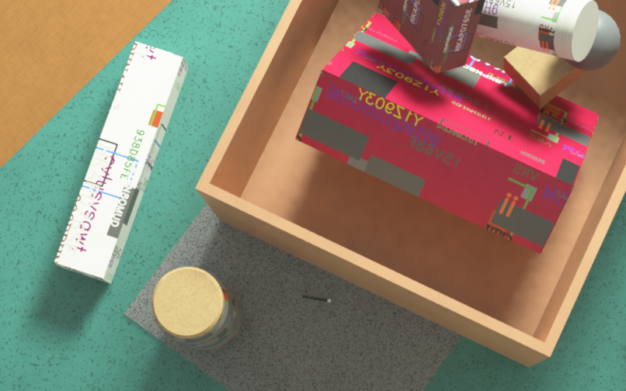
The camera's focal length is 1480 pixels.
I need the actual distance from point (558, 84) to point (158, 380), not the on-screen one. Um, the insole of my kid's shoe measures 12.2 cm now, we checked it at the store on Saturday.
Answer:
~42.8 cm.
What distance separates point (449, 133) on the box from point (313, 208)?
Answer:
~20.6 cm.
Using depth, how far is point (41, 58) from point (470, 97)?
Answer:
~109.3 cm.
